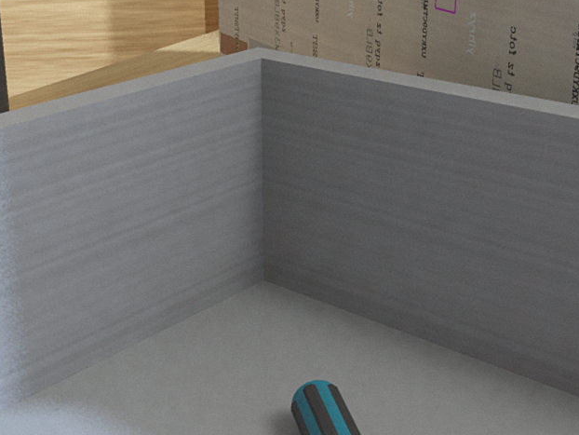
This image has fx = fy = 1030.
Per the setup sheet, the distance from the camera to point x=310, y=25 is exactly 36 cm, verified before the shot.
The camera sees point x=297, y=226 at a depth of 27.3 cm.
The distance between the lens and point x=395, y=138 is 24.4 cm.
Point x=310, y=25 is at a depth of 36 cm.
